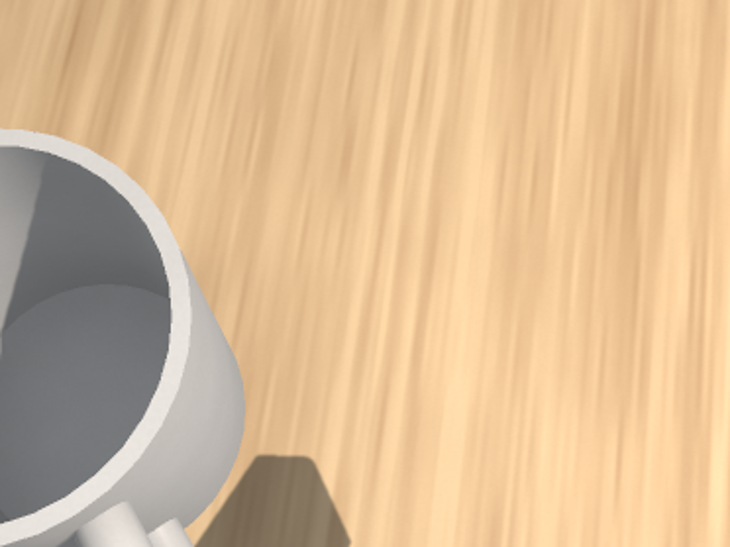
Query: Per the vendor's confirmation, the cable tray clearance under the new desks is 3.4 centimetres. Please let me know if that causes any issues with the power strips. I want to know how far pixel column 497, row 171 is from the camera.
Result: 23.7 centimetres.
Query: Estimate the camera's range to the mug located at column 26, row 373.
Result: 21.4 centimetres.
